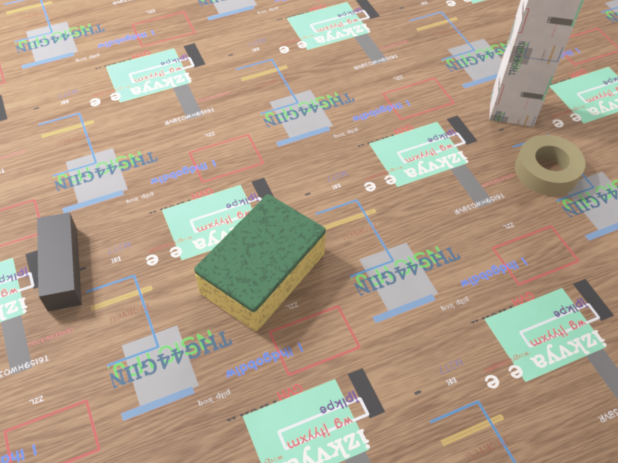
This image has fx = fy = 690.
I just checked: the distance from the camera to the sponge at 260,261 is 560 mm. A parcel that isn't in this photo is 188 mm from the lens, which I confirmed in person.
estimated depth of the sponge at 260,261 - 560 mm.
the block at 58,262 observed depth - 572 mm.
